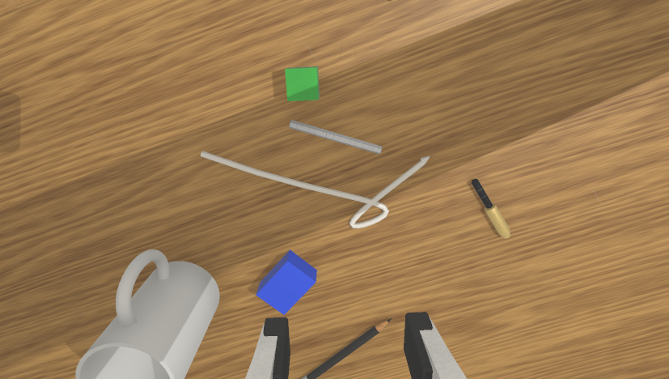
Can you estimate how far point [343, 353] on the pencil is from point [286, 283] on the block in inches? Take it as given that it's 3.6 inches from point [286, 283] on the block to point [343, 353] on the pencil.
3.6 inches
